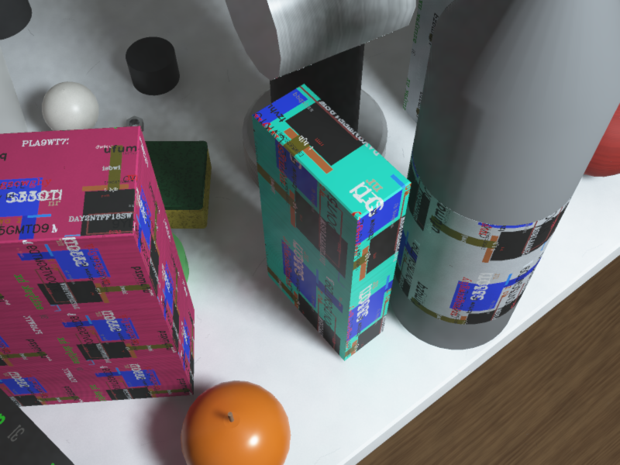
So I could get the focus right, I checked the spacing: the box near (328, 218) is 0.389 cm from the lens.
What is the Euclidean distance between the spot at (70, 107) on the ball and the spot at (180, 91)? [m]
That's roughly 0.097 m.
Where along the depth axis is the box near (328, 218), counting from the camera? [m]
0.389 cm can't be right. It looks like about 0.389 m.
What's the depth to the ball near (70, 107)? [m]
Around 0.576 m.
